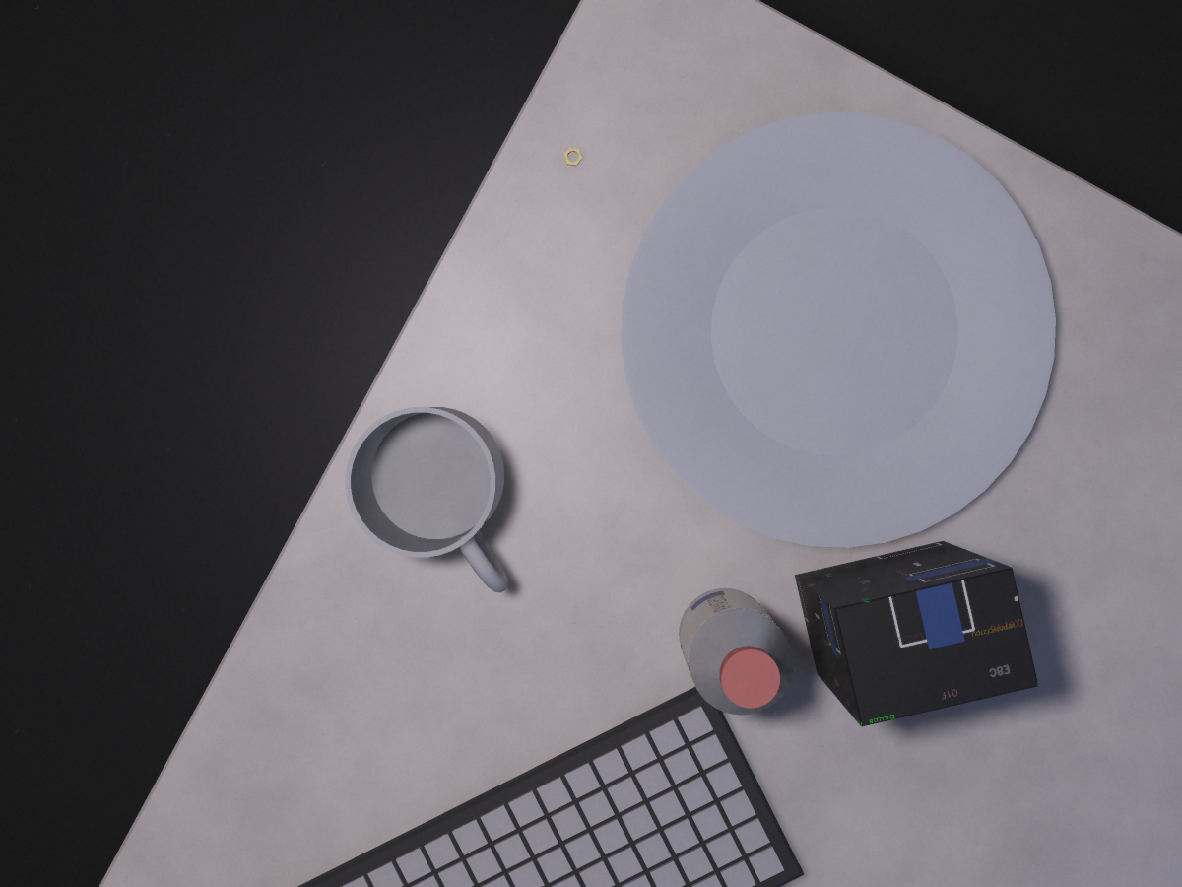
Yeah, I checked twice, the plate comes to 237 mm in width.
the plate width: 237 mm
